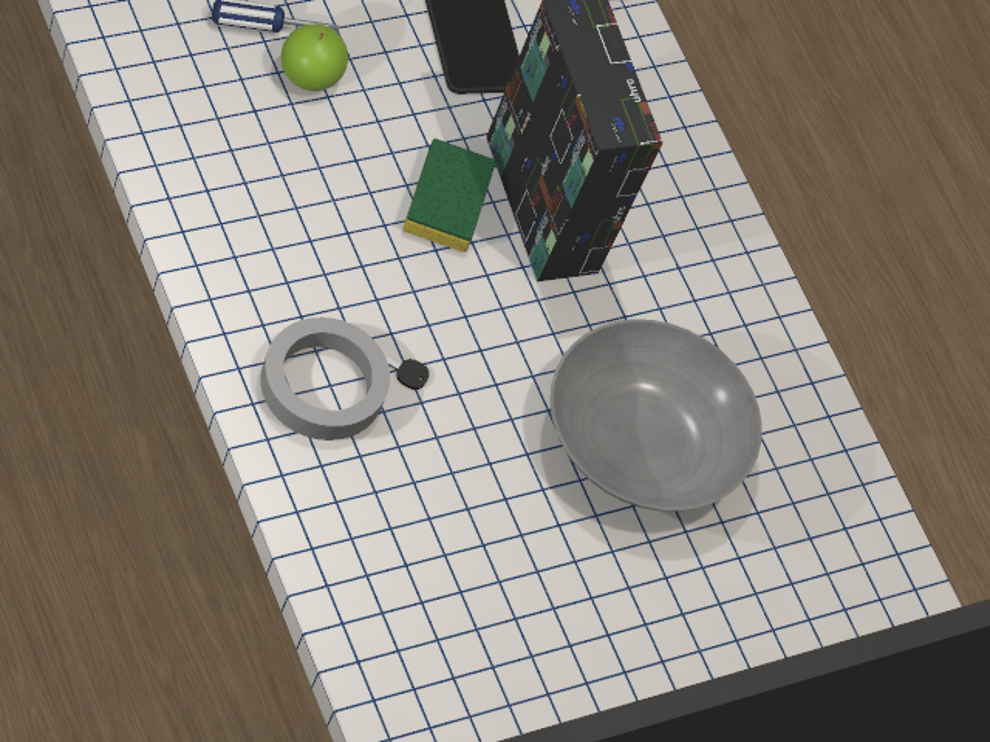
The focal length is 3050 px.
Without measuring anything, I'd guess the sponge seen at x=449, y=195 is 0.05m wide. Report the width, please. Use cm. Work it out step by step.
Depth ~ 267.9 cm
Opposite edges: (418, 185), (481, 206)
Size in pixels = sqrt((481 - 418)**2 + (206 - 185)**2) = 66 px
Actual size = depth * size in pixels / focal length = 267.9 * 66 / 3050 = 5.8 cm
